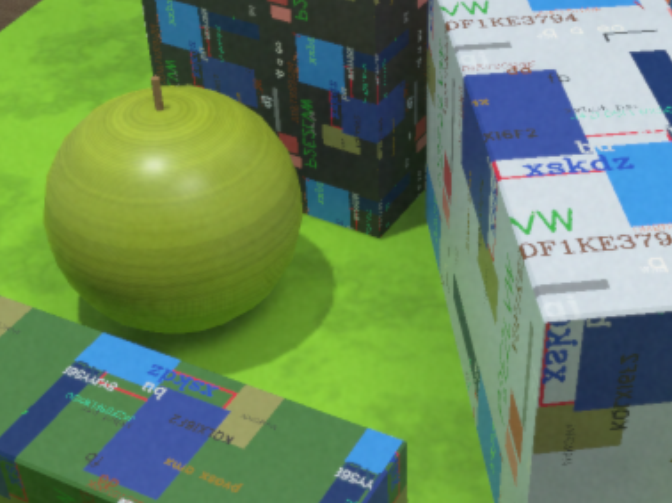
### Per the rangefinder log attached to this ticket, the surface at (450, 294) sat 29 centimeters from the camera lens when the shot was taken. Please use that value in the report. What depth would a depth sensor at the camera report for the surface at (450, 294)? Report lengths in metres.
The z-distance from the camera to the surface at (450, 294) is 0.29 m.

